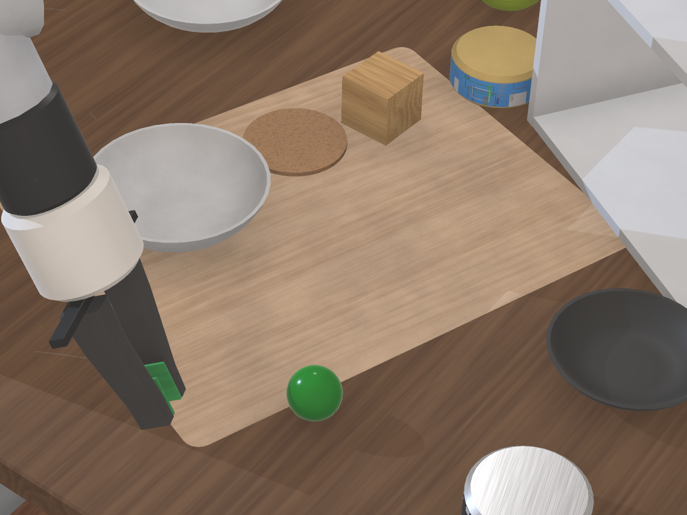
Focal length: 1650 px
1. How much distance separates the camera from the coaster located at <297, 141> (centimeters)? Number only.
140.2
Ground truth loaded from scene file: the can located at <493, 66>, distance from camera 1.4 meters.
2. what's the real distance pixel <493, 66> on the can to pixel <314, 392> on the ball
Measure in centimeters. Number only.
40.8
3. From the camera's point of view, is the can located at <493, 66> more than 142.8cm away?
Nope.
